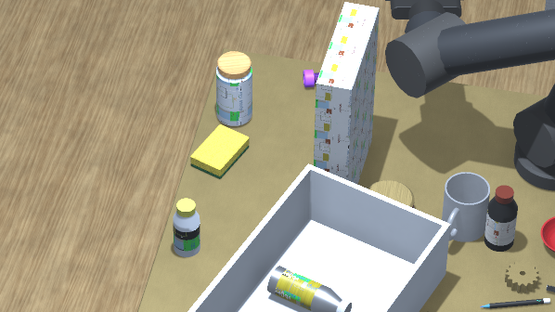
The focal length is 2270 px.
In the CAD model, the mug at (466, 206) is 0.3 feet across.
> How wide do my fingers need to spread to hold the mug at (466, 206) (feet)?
0.3 feet wide.
